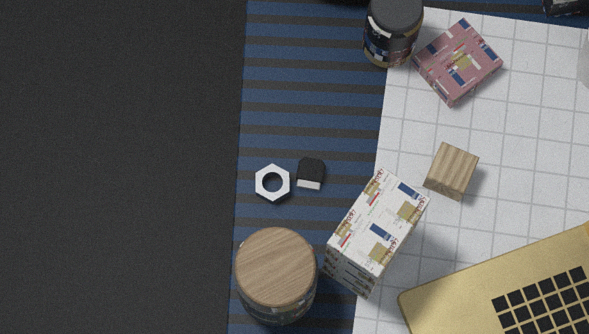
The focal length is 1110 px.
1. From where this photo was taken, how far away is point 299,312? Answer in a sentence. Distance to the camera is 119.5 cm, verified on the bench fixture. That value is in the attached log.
The answer is 119.5 cm.
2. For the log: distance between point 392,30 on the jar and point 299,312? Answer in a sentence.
It comes to 32.2 cm.
